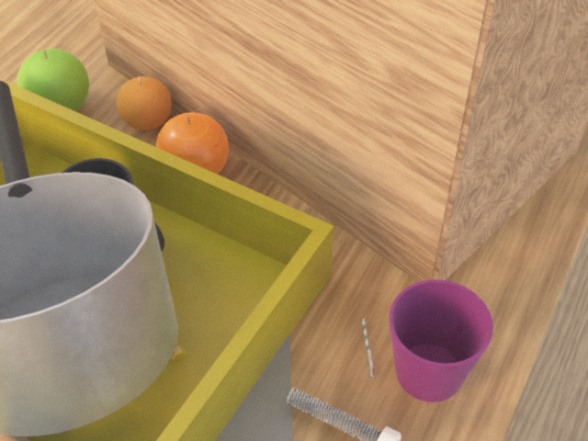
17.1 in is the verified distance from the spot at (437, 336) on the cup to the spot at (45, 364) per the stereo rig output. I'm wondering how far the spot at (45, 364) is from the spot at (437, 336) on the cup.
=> 17.1 in
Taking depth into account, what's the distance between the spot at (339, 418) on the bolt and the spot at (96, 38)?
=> approx. 29.9 in
